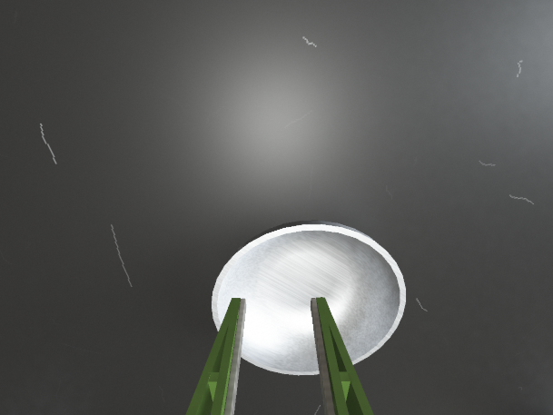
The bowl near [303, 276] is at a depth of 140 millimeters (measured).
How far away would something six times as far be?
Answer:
840 millimeters
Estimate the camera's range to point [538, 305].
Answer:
about 155 millimeters
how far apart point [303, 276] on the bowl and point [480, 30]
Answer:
about 126 millimeters
